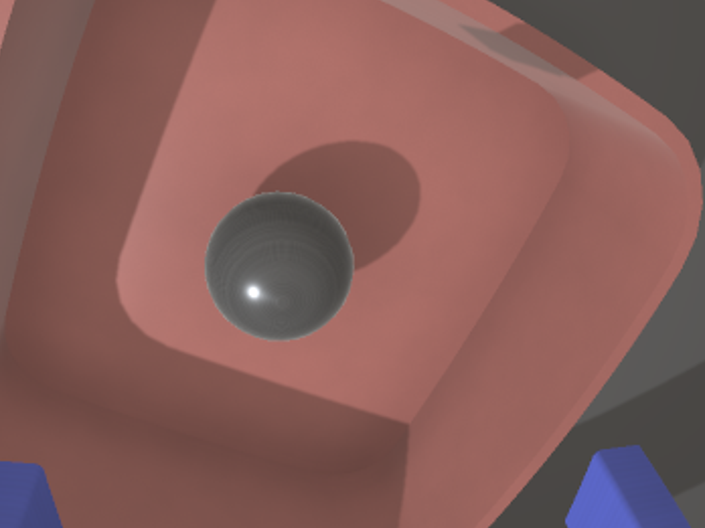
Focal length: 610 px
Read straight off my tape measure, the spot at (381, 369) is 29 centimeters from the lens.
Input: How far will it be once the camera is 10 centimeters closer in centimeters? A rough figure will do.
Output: 19
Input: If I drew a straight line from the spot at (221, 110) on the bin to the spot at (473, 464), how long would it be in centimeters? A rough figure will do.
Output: 18
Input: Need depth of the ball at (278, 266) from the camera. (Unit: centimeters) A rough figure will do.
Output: 20
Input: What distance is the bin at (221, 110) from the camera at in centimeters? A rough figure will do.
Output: 23
